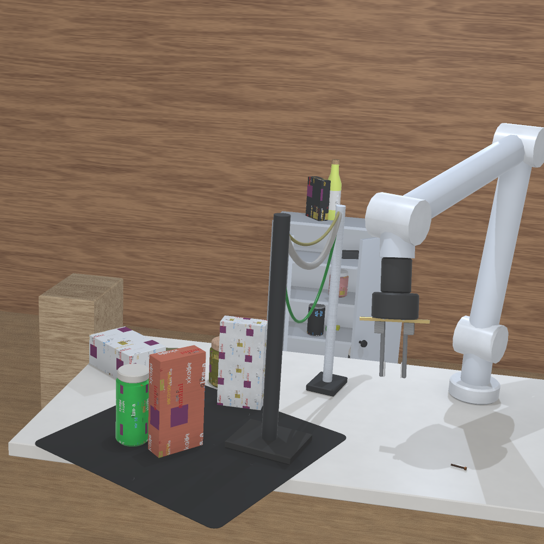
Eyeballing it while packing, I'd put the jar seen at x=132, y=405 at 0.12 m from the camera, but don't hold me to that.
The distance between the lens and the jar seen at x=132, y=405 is 1.46 m.
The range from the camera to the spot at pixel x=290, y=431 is 1.55 m.
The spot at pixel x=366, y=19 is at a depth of 3.6 m.
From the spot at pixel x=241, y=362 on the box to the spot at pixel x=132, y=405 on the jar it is 0.27 m.
